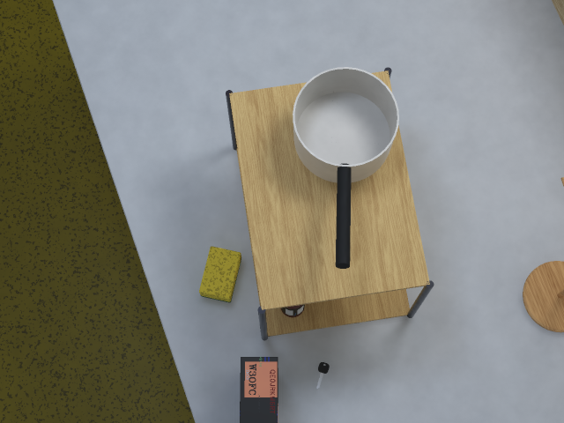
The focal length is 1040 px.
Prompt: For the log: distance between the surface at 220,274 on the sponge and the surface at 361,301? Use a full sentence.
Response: The surface at 220,274 on the sponge and the surface at 361,301 are 0.27 m apart.

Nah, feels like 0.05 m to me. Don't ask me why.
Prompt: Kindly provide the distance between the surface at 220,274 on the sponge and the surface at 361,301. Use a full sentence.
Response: Between the surface at 220,274 on the sponge and the surface at 361,301, the distance is 0.27 m.

